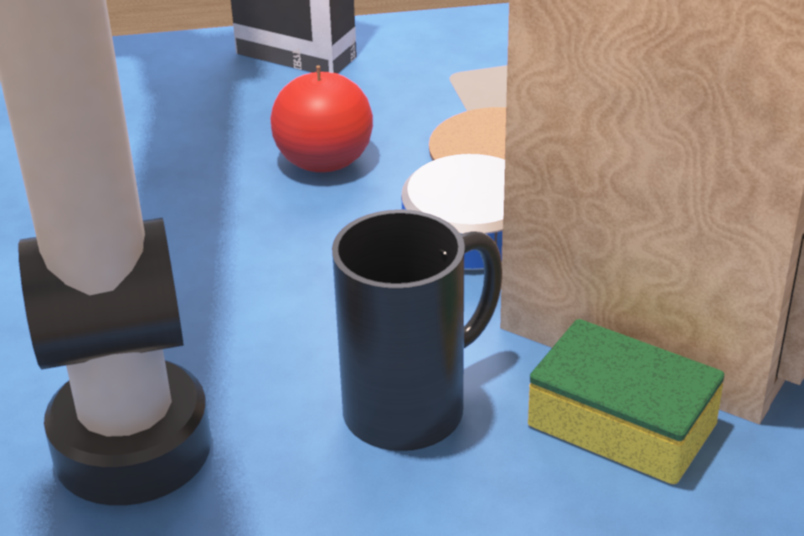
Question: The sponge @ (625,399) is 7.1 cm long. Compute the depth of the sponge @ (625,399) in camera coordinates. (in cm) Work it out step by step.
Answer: Actual size = 7.1 cm (given)
Endpoints: (538, 364), (710, 432)
Apparent size = sqrt((710 - 538)^2 + (432 - 364)^2) = 185 px
Focal length ≈ 1370 px
Distance = focal length * actual size / apparent size = 1370 * 7.1 / 185 = 52.6 cm
